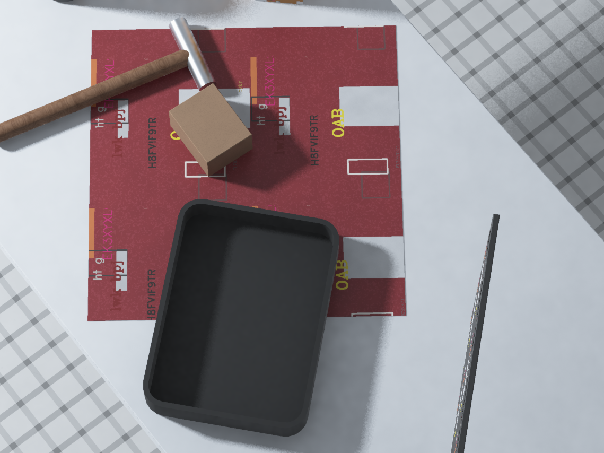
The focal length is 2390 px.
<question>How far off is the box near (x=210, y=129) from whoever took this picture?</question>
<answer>roughly 3.3 m</answer>
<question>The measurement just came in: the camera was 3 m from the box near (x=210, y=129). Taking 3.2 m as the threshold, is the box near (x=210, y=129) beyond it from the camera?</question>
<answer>no</answer>
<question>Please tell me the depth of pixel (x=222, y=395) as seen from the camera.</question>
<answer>roughly 2.92 m</answer>
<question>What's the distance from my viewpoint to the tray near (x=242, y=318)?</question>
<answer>roughly 2.96 m</answer>
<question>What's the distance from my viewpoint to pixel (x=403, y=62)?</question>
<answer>roughly 3.09 m</answer>
